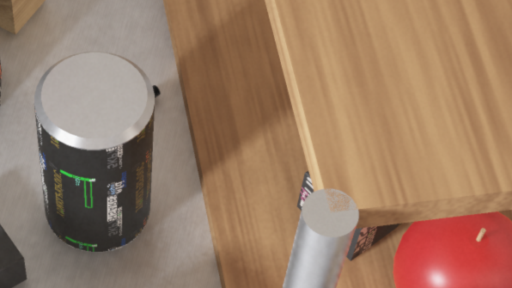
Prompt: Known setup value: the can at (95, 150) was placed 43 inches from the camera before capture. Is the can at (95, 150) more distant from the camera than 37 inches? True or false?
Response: True

